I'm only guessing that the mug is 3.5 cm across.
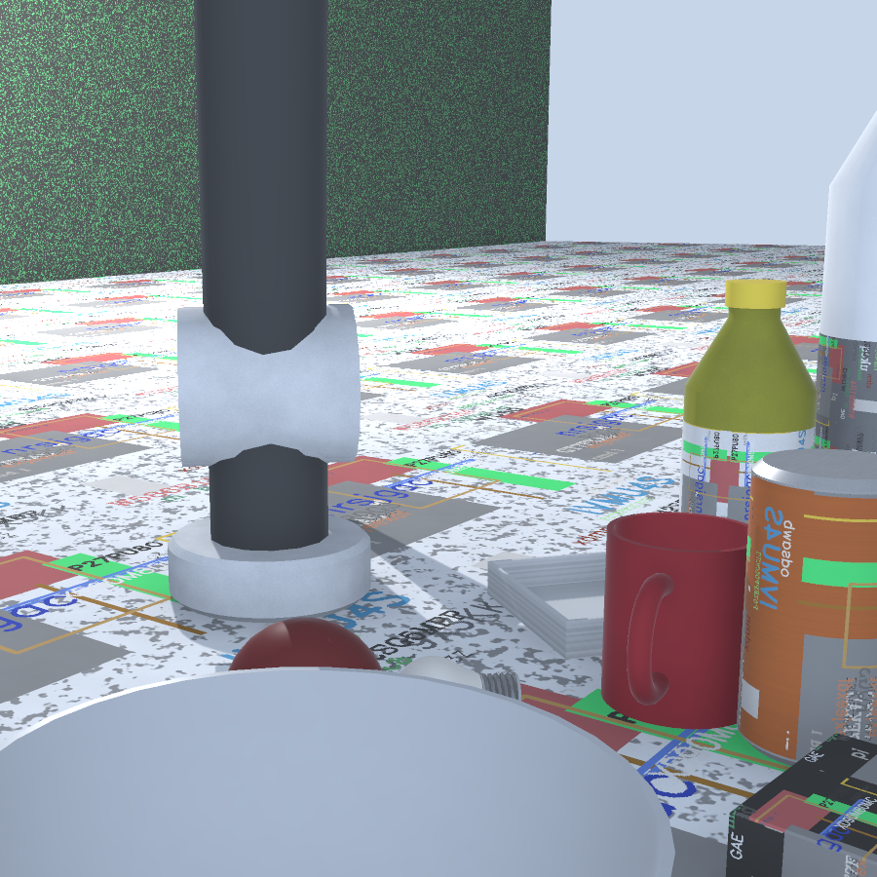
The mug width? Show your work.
Depth ≈ 55.0 cm
Edge pixels: (603, 615), (741, 624)
Size in pixels = √((741 − 603)² + (624 − 615)²) = 138 px
Focal length ≈ 1240 px
Actual size = depth × size in pixels / focal length = 55.0 × 138 / 1240 = 6.1 cm
